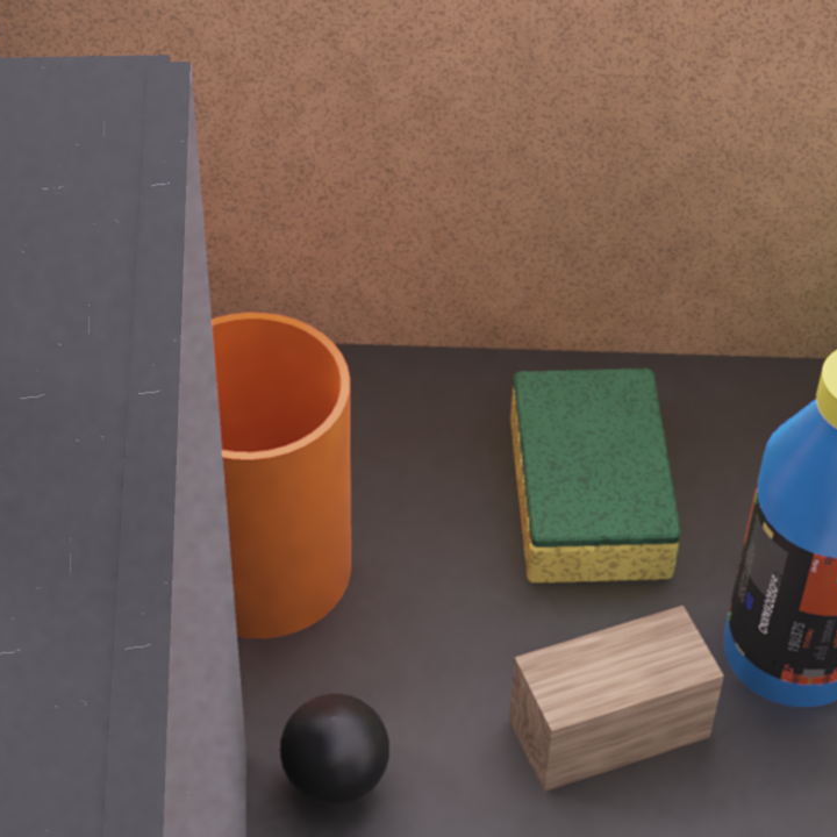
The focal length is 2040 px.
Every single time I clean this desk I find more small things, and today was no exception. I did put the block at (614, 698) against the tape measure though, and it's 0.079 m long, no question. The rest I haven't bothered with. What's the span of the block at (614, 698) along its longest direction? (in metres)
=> The overall length of the block at (614, 698) works out to 0.079 m.
